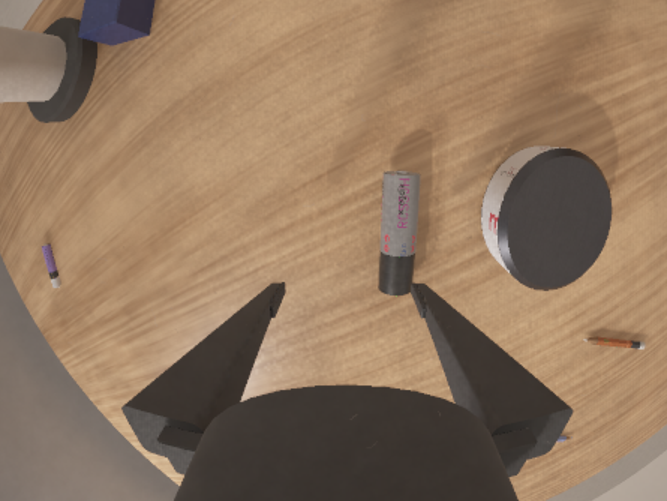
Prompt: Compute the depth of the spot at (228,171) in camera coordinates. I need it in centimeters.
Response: Maybe 18.6 cm.

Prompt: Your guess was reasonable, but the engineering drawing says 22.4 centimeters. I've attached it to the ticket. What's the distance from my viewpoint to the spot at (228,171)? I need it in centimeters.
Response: Depth: 22.4 cm.

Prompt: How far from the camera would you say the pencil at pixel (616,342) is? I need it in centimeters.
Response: The camera is 23.4 cm from the pencil at pixel (616,342).

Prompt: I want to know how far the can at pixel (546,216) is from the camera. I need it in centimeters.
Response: 17.1 cm.

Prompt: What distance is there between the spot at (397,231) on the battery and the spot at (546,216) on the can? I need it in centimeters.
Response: It comes to 10 cm.

